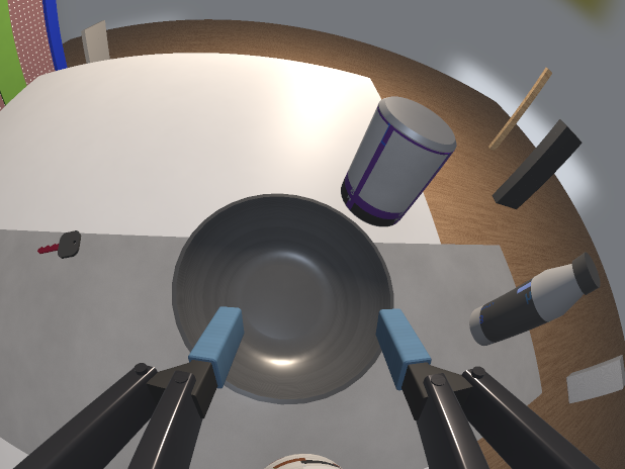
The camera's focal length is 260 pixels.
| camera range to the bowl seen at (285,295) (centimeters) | 19 |
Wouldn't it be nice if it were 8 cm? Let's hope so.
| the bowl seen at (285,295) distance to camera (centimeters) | 19 |
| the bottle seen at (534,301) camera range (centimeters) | 14 |
